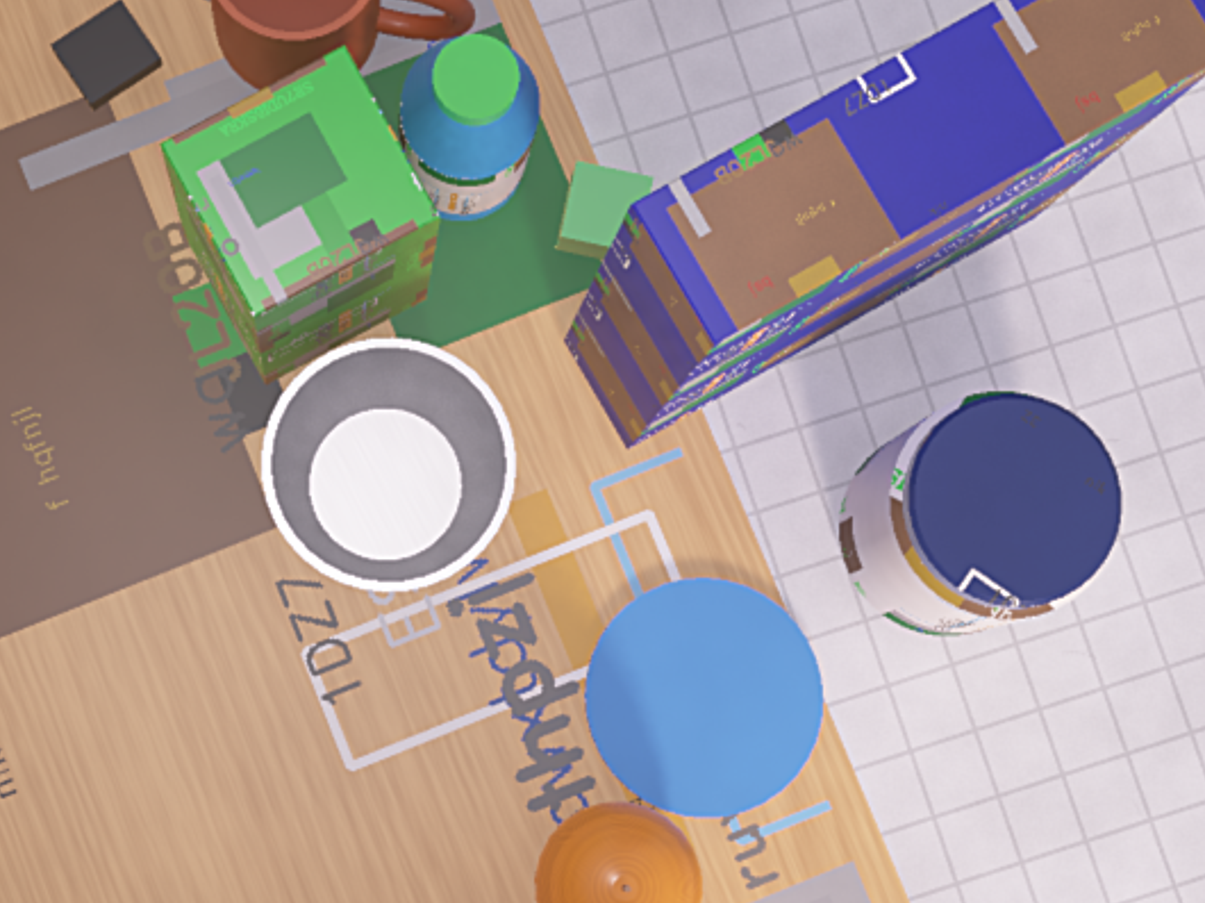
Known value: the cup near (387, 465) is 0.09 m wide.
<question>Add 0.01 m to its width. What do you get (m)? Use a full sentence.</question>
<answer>That comes to 0.1 m.</answer>
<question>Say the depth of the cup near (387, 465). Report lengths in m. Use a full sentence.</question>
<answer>The camera sees the cup near (387, 465) at a depth of 1.23 m.</answer>
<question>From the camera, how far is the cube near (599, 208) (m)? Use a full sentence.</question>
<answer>The range from the camera to the cube near (599, 208) is 1.22 m.</answer>
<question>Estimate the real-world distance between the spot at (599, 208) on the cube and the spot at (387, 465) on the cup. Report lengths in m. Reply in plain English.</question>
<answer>Straight-line distance, the spot at (599, 208) on the cube to the spot at (387, 465) on the cup: 0.12 m.</answer>
